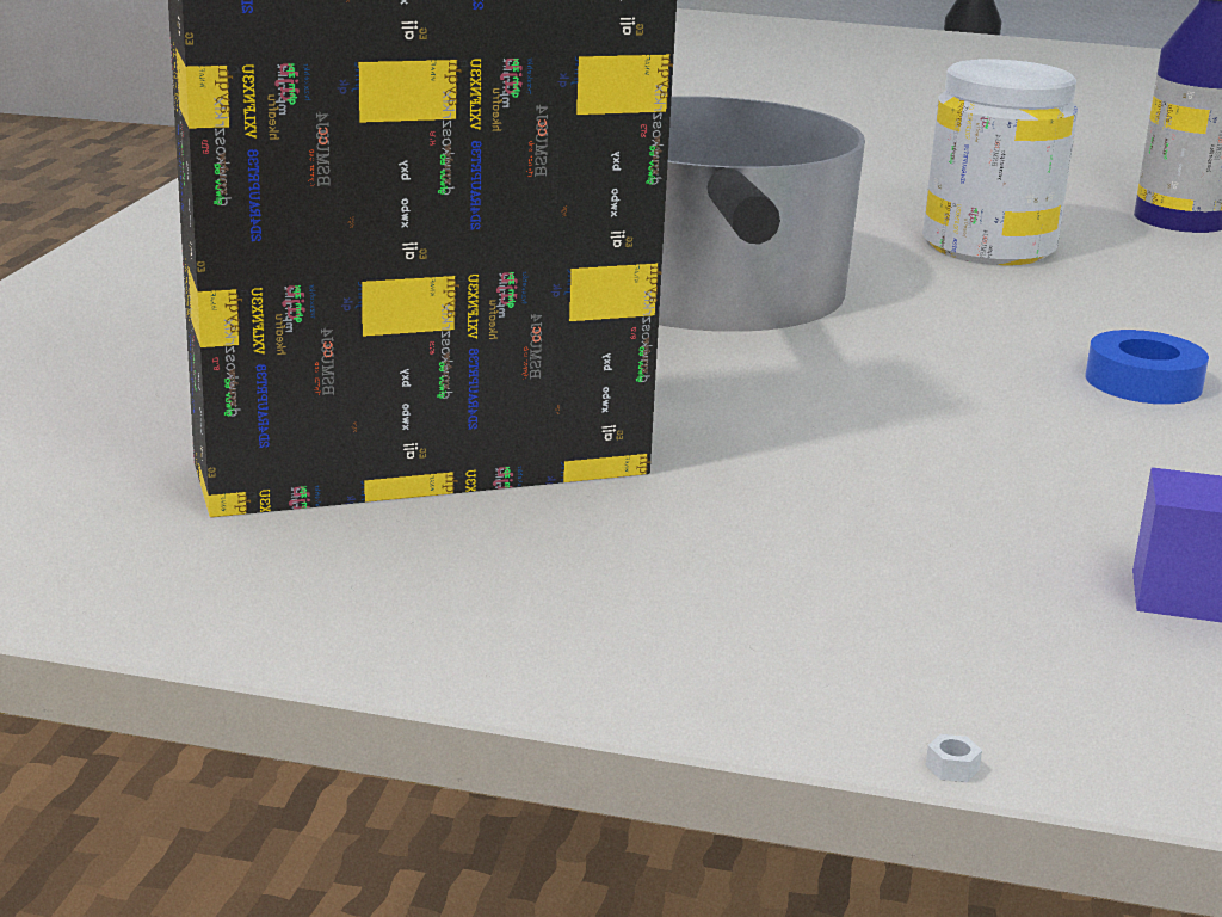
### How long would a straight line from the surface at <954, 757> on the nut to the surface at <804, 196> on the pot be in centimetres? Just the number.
45.5

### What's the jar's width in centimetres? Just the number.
8.4

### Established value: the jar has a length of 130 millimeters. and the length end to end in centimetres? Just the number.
13

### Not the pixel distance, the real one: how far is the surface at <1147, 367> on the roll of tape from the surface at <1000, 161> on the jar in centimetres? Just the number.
22.9

